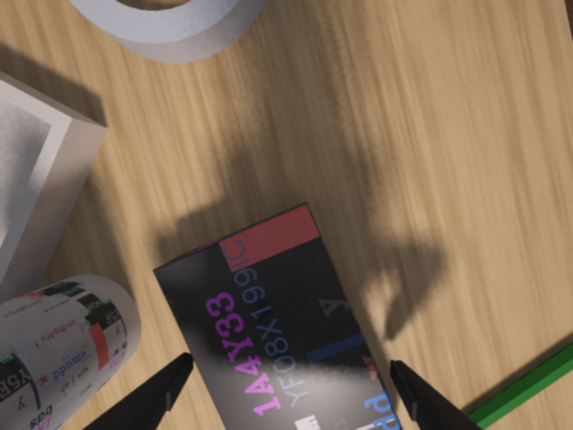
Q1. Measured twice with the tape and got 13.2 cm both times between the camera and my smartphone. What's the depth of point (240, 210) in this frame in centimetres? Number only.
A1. 17.6

